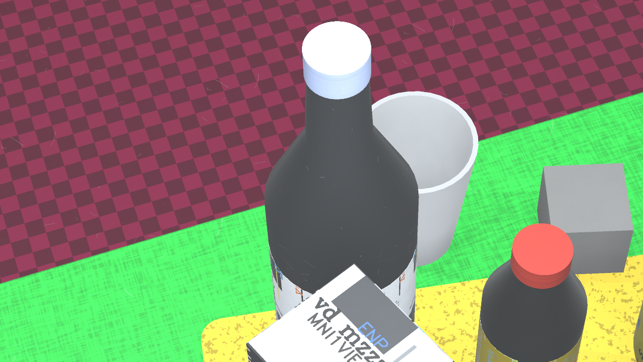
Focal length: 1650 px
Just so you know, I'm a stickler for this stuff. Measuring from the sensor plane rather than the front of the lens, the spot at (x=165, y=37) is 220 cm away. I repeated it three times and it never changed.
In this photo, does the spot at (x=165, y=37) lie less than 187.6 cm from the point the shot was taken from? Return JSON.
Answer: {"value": false}
